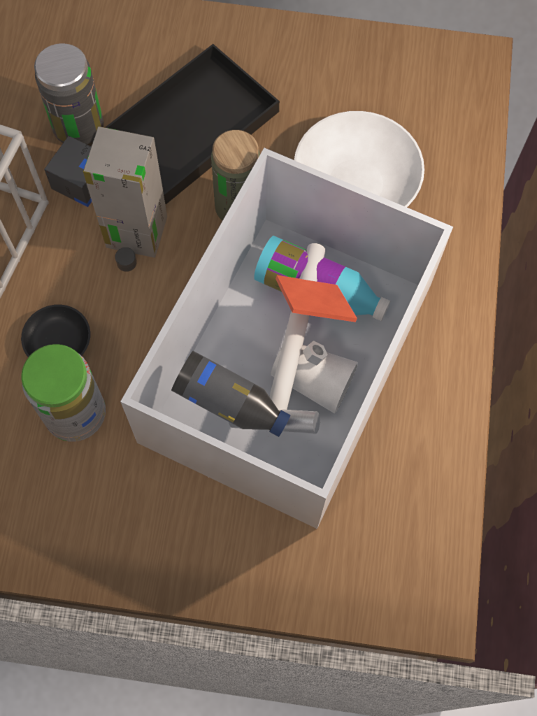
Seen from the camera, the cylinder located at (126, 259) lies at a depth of 136.5 cm.
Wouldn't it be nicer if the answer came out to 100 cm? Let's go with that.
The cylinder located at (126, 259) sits 136.5 cm from the camera.
